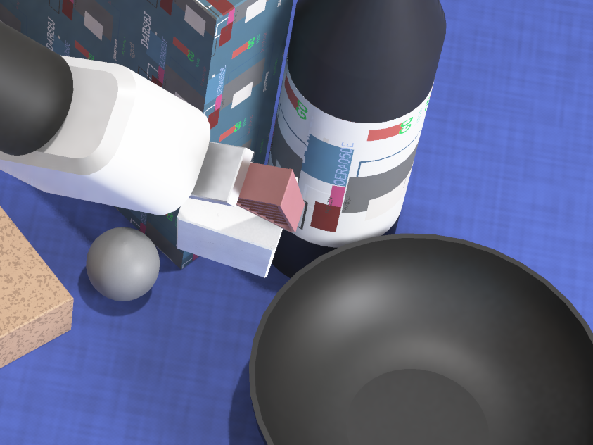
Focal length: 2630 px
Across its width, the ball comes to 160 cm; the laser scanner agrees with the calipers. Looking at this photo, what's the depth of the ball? 140 cm.
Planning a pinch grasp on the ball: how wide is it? It looks closer to 4 cm, so I'd double-check that 160 cm.
